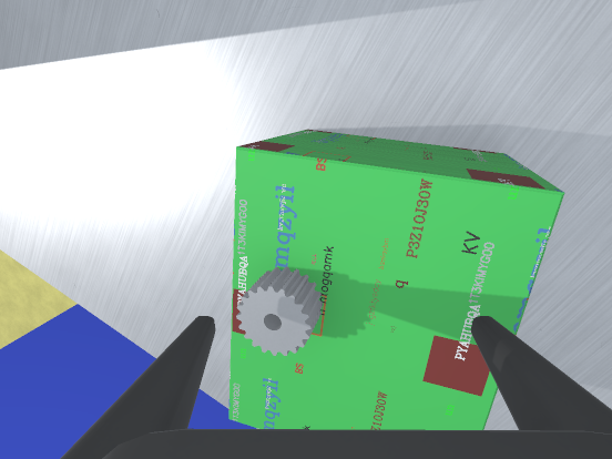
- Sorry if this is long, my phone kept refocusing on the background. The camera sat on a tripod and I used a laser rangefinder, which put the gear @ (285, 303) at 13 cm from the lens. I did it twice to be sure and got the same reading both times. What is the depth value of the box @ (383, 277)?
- 14 cm
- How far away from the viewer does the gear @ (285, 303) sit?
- 13 cm
